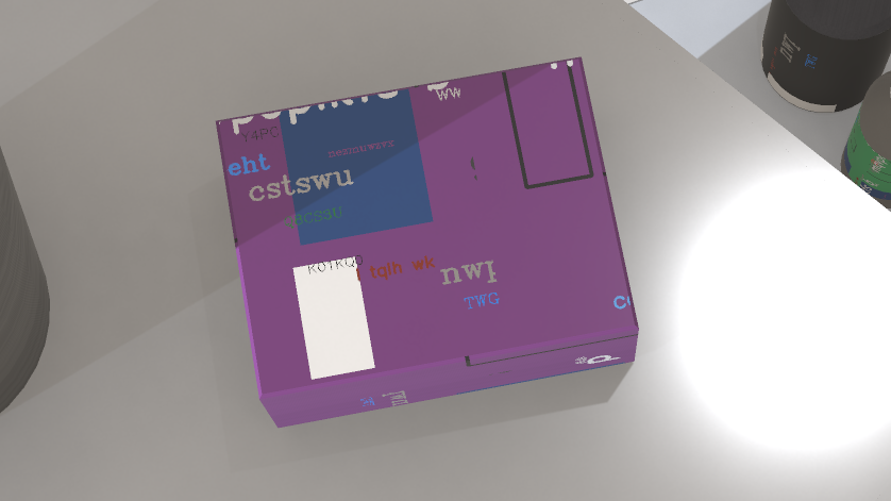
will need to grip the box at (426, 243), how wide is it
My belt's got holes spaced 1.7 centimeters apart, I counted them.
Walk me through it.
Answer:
Depth: about 40.1 cm
Opposite edges: (240, 275), (612, 209)
Size in pixels = sqrt((612 - 240)^2 + (275 - 209)^2) = 378 px
Focal length: about 1870 px
Real size = depth * size in pixels / focal length = 40.1 * 378 / 1870 = 8.1 cm
